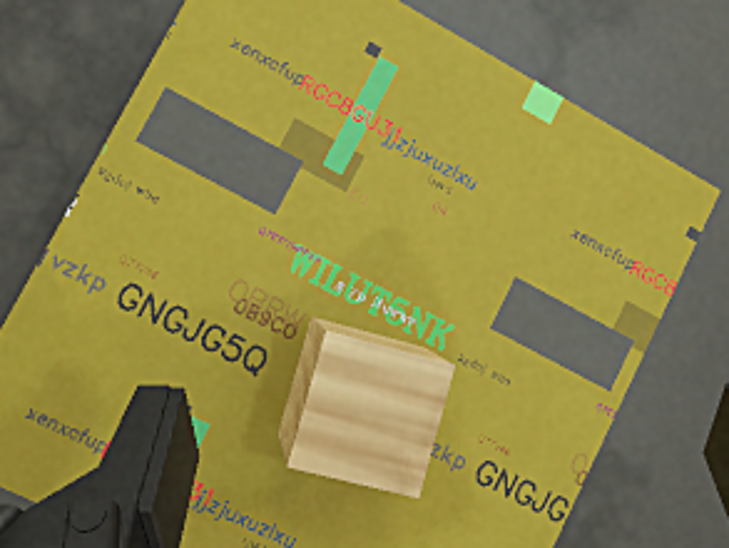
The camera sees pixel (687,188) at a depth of 10 inches.
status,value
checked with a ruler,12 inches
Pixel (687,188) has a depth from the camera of 12 inches.
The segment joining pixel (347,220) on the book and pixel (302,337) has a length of 1.7 inches.
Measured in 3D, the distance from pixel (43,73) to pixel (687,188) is 9.4 inches.
